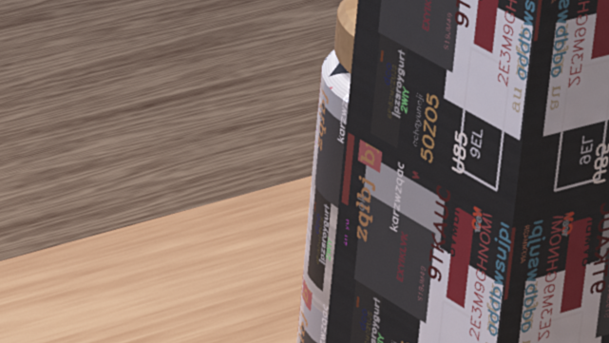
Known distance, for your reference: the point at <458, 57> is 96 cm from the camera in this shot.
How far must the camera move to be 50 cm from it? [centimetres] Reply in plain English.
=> It works out to 46 cm.
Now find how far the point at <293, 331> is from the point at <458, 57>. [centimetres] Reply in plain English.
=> I get 24.1 cm.
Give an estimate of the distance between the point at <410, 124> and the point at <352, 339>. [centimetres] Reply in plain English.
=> It comes to 6.9 cm.
